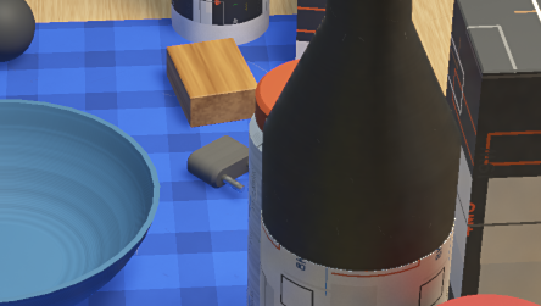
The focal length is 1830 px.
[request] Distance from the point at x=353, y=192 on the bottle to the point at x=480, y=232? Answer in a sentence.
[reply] A straight line from the point at x=353, y=192 on the bottle to the point at x=480, y=232 would be 14.9 cm long.
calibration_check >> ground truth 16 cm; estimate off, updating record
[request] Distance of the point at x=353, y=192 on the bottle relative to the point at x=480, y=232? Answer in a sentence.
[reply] Taking depth into account, the point at x=353, y=192 on the bottle and the point at x=480, y=232 are 16 cm apart.
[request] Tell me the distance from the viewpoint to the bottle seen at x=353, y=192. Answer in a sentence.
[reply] The z-distance from the camera to the bottle seen at x=353, y=192 is 71.9 cm.
